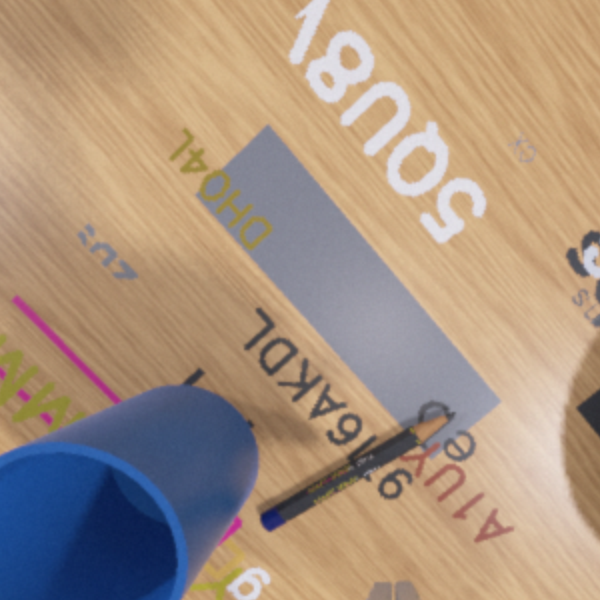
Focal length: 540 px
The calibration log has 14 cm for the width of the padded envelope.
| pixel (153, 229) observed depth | 26 cm. |
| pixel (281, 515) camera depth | 24 cm. |
